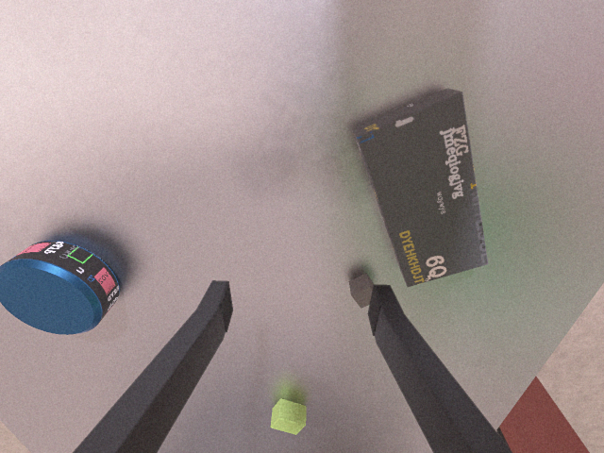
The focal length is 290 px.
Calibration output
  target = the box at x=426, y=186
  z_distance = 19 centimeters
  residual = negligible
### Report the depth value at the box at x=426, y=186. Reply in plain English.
The answer is 19 centimeters.

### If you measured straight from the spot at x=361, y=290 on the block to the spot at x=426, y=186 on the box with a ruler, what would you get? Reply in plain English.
It comes to 10.1 centimeters.

